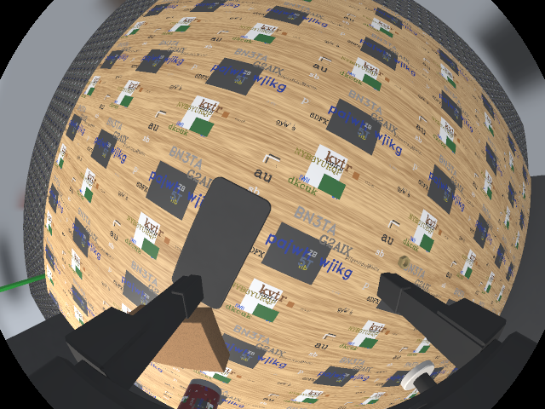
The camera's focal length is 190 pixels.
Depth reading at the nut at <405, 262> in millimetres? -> approximately 208 millimeters
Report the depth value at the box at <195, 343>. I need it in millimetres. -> approximately 176 millimeters
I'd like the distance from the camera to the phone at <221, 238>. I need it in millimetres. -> approximately 208 millimeters
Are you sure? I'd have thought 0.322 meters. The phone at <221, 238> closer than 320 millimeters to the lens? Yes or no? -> yes
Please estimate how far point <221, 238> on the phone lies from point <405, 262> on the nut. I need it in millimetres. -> approximately 251 millimeters
